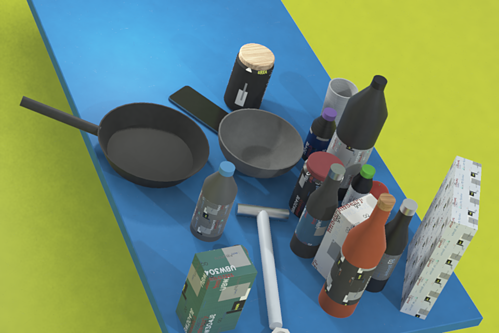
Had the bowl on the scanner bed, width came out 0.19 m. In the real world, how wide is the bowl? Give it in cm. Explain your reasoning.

True size = 19.0 cm (your figure)
Answer: 19.0 cm
